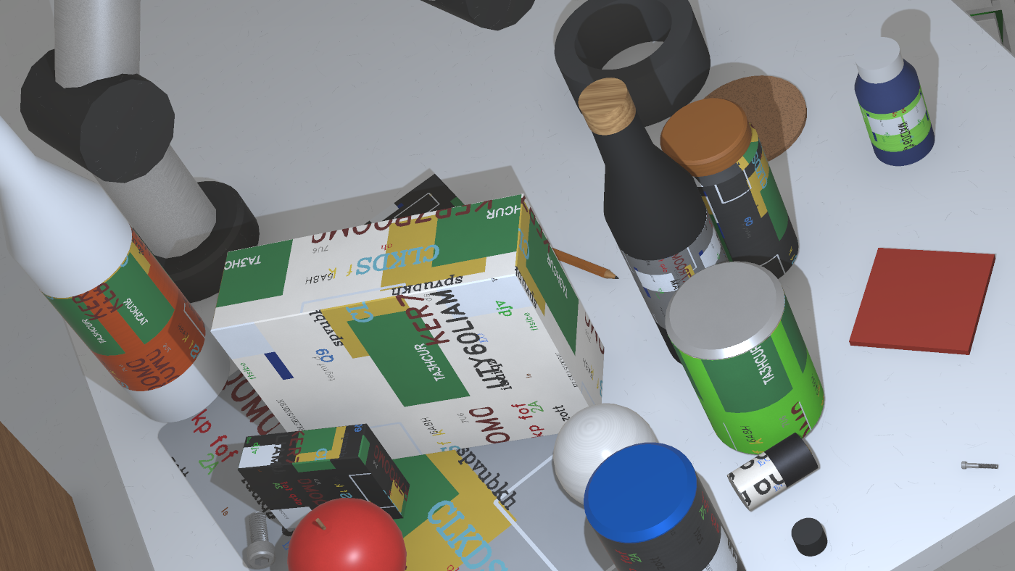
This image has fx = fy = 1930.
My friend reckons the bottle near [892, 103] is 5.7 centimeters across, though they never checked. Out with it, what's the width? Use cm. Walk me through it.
Distance from the camera ≈ 128.8 cm
Edge pixels: (861, 110), (921, 92)
Size in the image = √((921 - 861)² + (110 - 92)²) = 63 px
Physical size = distance from the camera · size in the image / focal length = 128.8 · 63 / 1930 = 4.2 cm
